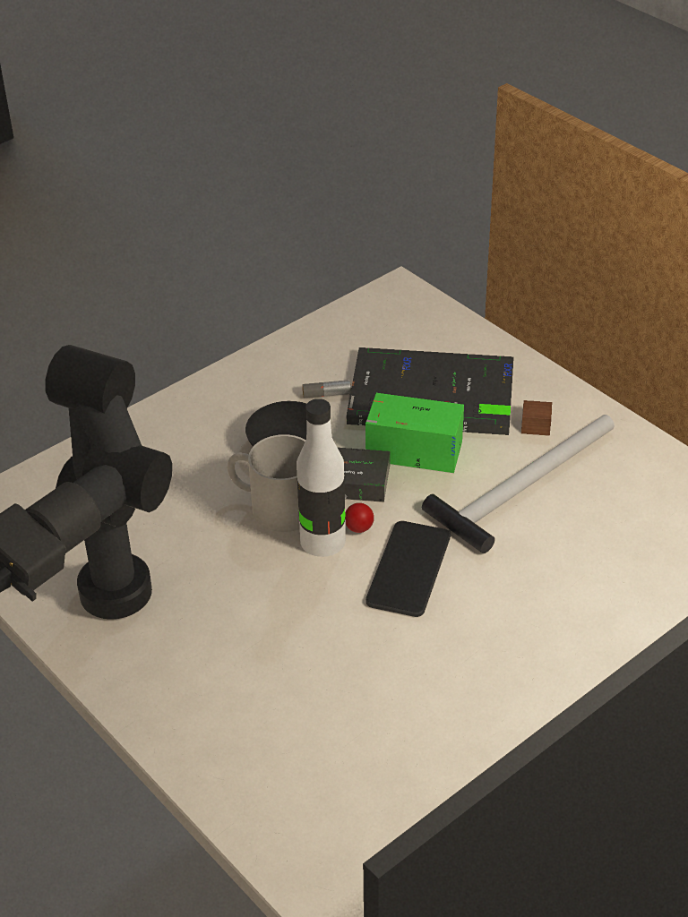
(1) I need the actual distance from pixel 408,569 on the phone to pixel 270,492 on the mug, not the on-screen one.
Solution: About 0.21 m.
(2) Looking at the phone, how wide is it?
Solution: Somewhere near 0.08 m.
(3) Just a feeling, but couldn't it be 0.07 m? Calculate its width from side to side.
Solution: Around 0.08 m, I'd say.
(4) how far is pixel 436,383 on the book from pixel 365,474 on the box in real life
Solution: Roughly 0.23 m in a straight line.
